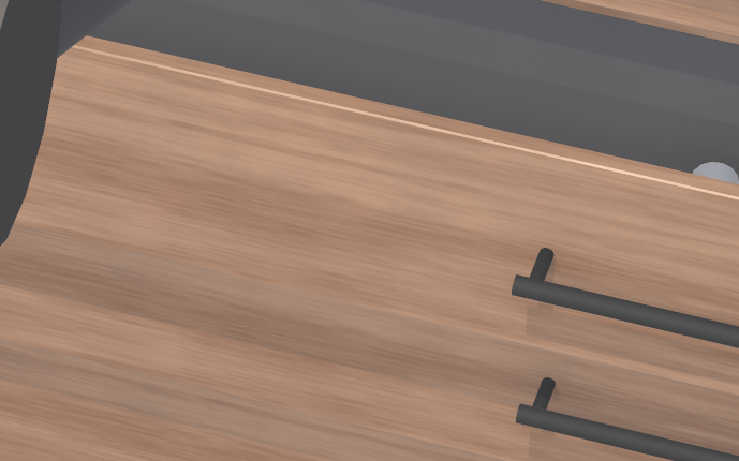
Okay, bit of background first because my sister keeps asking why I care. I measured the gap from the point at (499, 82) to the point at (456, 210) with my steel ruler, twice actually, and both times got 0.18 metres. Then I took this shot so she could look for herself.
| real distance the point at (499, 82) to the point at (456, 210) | 0.18 metres |
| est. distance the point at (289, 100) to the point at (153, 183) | 0.12 metres |
